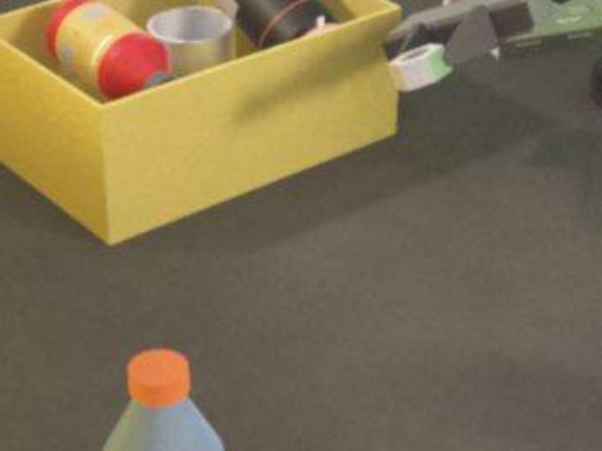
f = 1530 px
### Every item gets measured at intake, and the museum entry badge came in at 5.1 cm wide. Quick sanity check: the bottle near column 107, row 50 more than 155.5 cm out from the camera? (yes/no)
no

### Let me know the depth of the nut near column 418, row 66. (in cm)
113.8

